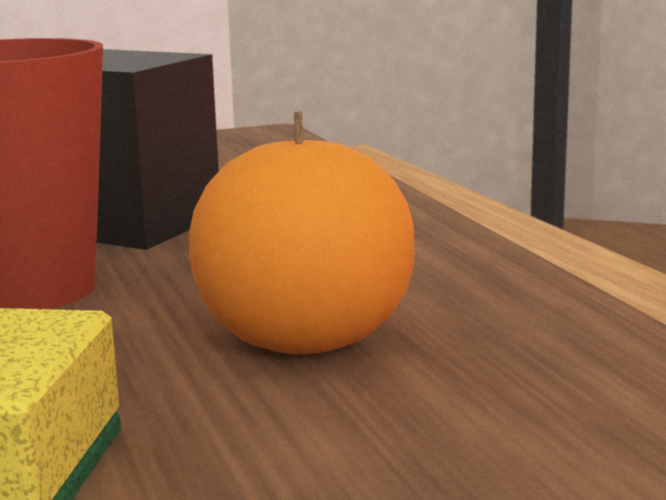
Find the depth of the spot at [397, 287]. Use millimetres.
around 352 mm
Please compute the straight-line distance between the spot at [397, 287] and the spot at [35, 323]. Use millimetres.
around 113 mm
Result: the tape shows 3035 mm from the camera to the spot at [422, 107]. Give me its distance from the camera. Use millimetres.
3035 mm
